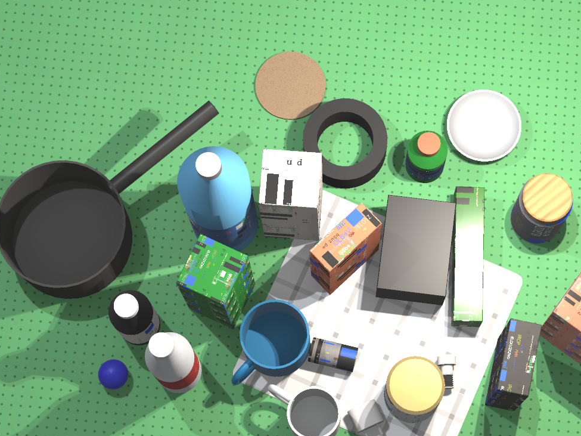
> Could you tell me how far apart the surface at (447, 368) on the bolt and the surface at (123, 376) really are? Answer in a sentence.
The Euclidean distance from the surface at (447, 368) on the bolt to the surface at (123, 376) measures 0.43m.
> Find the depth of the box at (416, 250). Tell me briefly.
The box at (416, 250) is at a depth of 2.13m.
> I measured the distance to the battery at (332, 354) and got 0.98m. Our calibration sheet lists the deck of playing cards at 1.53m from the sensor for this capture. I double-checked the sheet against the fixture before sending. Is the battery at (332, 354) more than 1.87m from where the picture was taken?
No
